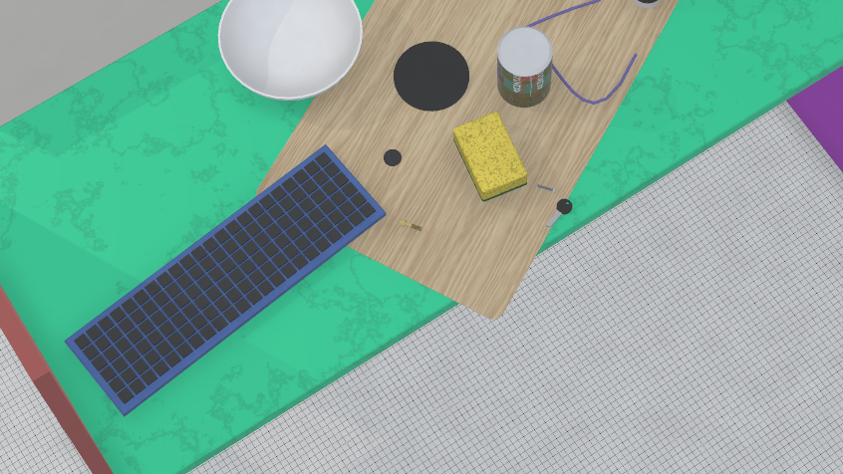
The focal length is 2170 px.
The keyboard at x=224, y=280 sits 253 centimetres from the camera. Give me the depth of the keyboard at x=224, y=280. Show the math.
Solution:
Distance = 253.0 cm (given)
So the depth is 253.0 cm.
